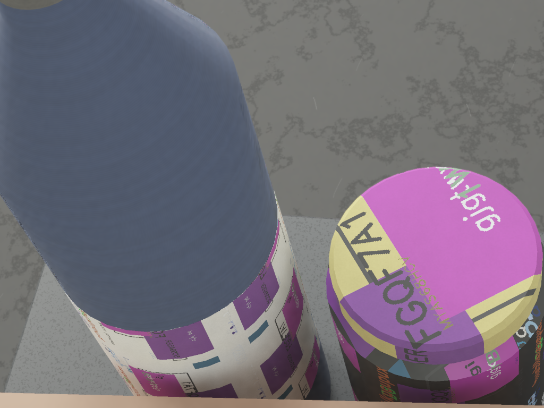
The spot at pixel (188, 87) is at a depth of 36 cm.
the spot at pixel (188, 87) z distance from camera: 36 cm
